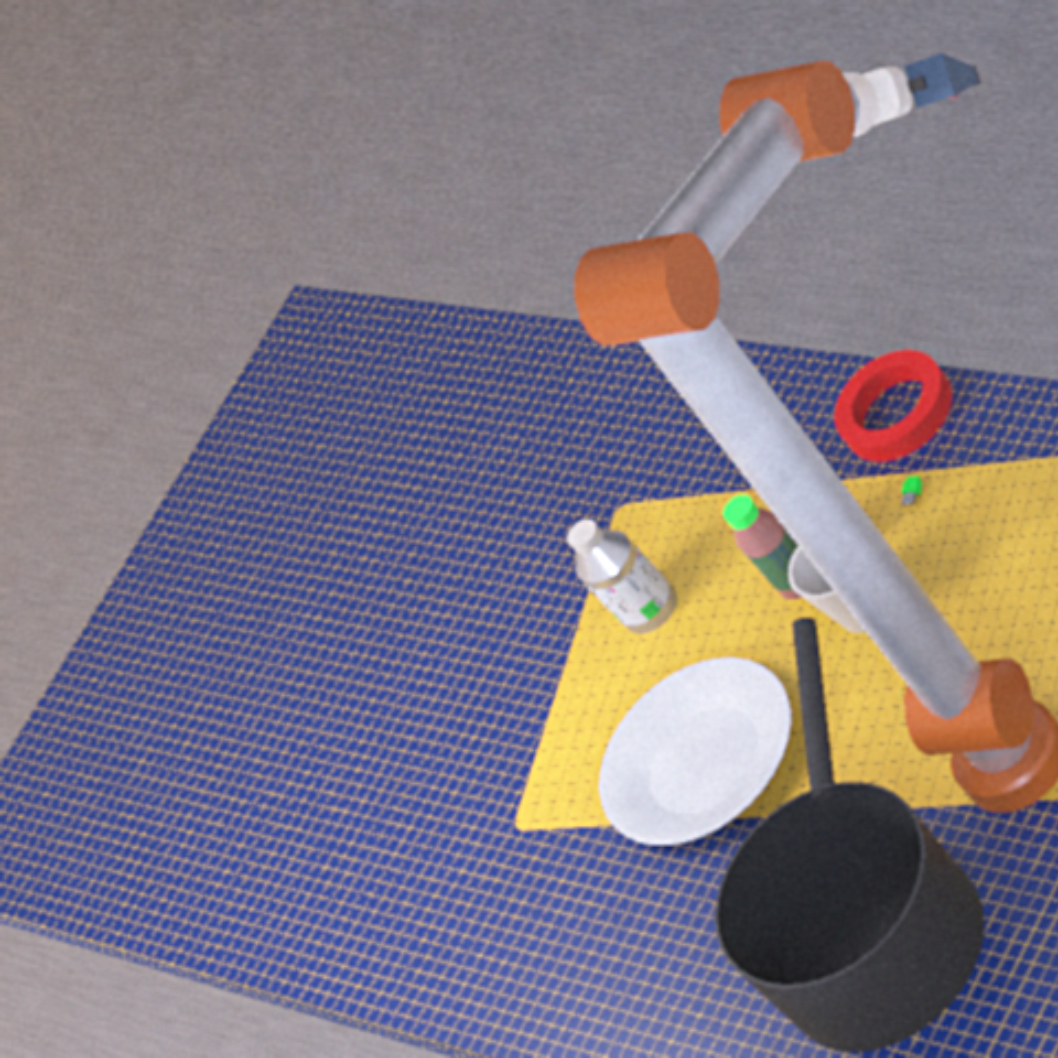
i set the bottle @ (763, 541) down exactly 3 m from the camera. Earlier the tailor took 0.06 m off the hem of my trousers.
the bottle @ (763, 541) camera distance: 3 m.
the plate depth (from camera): 3 m.
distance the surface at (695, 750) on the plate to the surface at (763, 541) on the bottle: 0.16 m.
